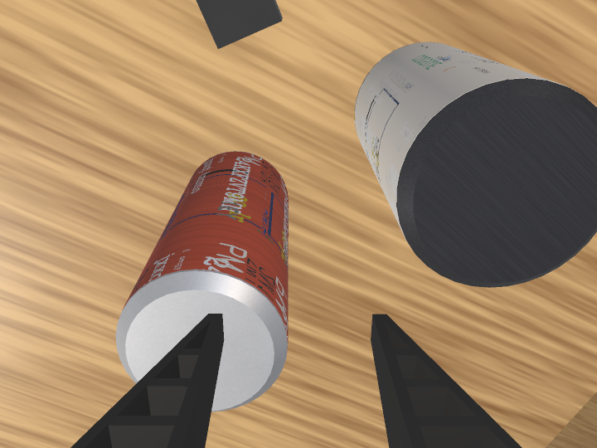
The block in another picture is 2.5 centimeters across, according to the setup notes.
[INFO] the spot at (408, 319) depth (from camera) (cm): 31.8
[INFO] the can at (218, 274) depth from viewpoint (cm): 15.5
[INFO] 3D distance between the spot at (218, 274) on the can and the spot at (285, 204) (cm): 10.3
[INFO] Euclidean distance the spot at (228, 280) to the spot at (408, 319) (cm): 18.8
